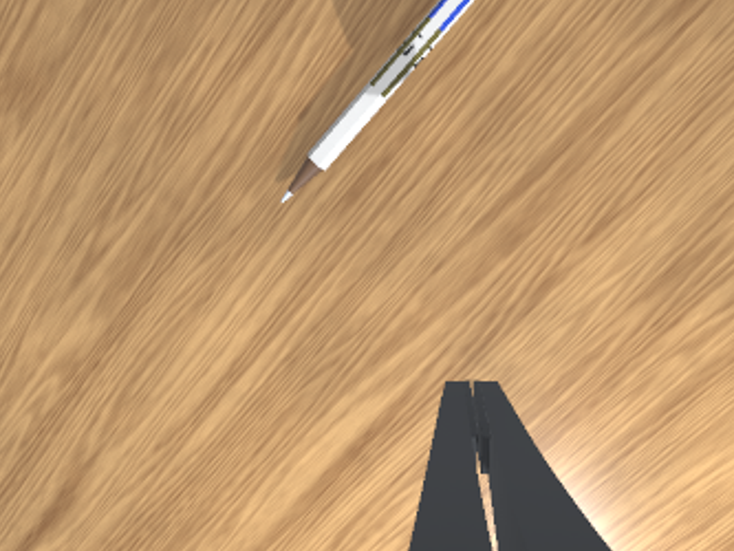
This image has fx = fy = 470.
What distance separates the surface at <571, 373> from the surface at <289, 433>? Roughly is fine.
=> 13 centimeters.
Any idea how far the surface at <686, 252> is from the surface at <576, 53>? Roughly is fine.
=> 9 centimeters.
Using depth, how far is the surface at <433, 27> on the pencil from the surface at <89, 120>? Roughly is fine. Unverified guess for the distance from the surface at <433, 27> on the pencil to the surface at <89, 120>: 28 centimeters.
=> 13 centimeters.
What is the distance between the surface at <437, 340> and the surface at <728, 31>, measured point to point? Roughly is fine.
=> 15 centimeters.
